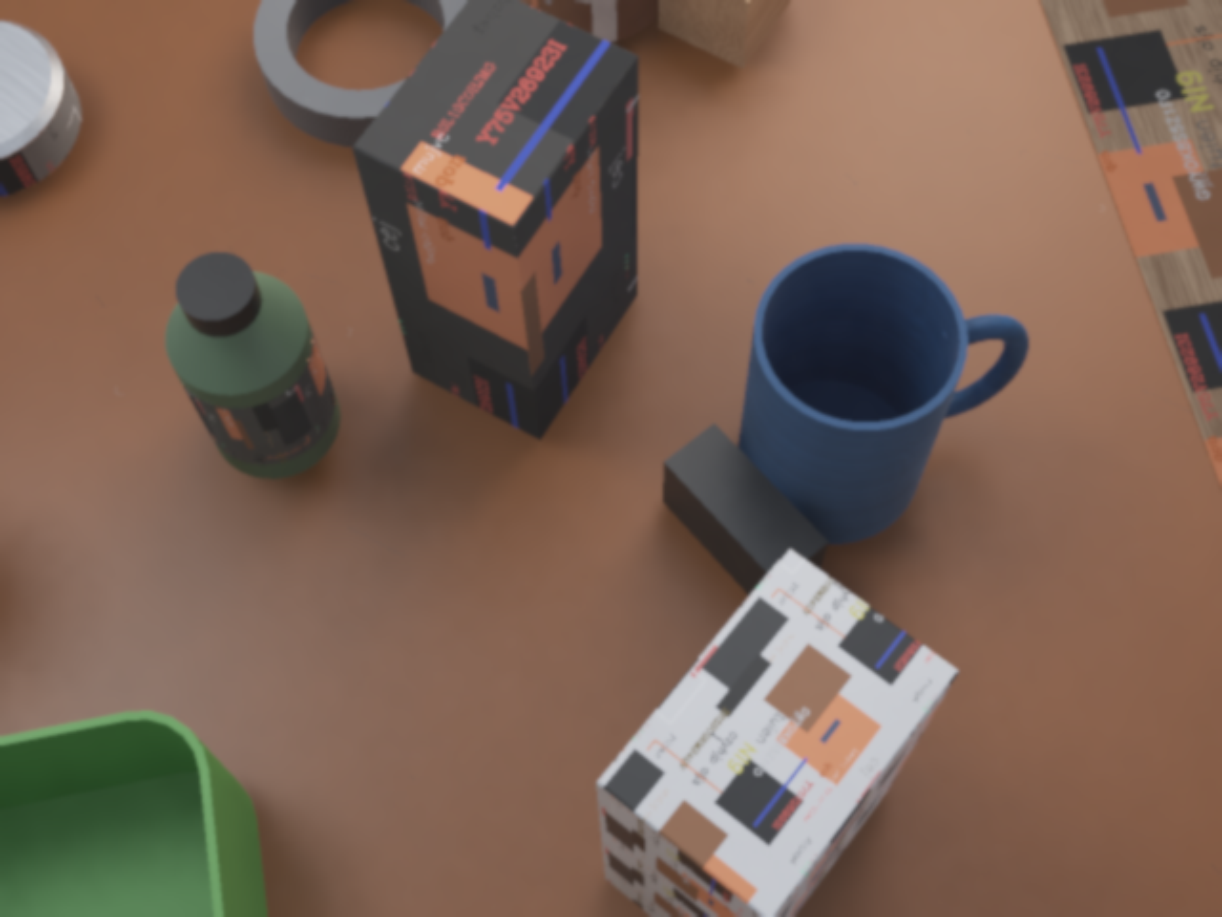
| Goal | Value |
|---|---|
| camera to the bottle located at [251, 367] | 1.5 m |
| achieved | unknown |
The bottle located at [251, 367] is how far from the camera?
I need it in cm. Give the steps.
Real span: about 5.4 cm
Edge pixels: (189, 394), (312, 333)
Apparent span = sqrt((312 - 189)^2 + (394 - 333)^2) = 137 px
Focal length: about 1620 px
Distance = focal length * real span / apparent span = 1620 * 5.4 / 137 = 63.9 cm
